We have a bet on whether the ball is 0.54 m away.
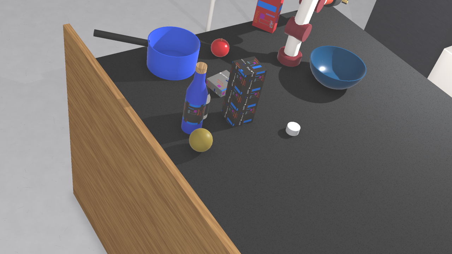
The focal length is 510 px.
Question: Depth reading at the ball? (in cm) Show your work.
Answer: Real size ~ 6.5 cm
Edge pixels: (192, 148), (209, 131)
Size in pixels = sqrt((209 - 192)**2 + (148 - 131)**2) = 24 px
Depth = focal length * real size / size in pixels = 510 * 6.5 / 24 = 138.1 cm
